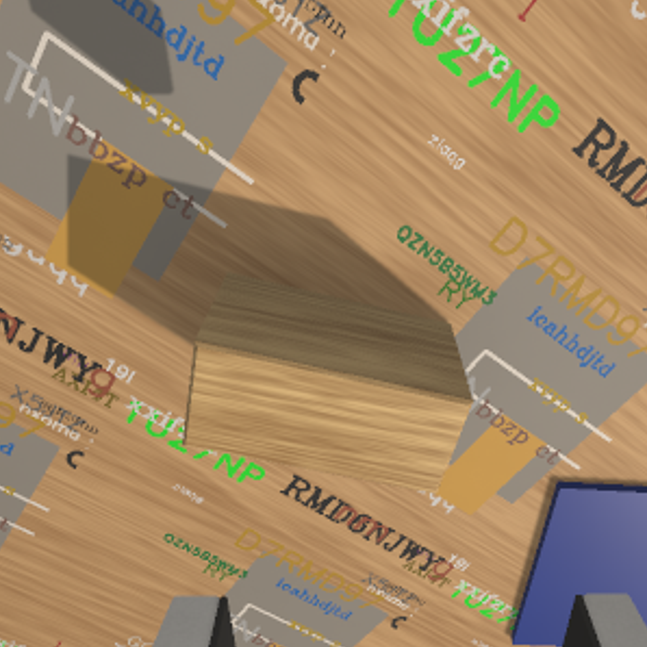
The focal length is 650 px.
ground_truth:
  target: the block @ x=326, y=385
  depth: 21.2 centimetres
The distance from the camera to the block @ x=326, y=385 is 21.2 centimetres.
